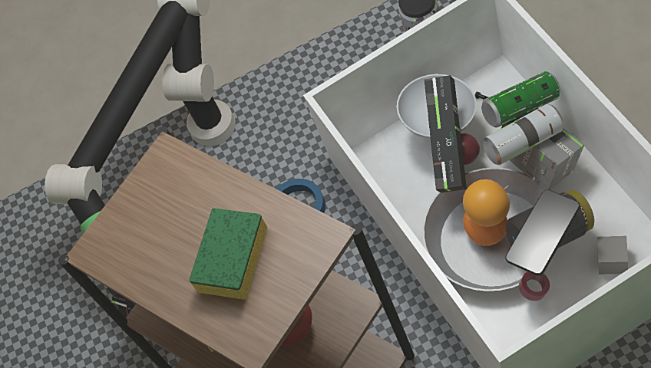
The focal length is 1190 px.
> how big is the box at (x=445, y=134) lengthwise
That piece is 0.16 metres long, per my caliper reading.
0.16 metres.
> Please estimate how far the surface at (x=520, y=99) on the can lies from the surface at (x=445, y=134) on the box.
0.11 metres.
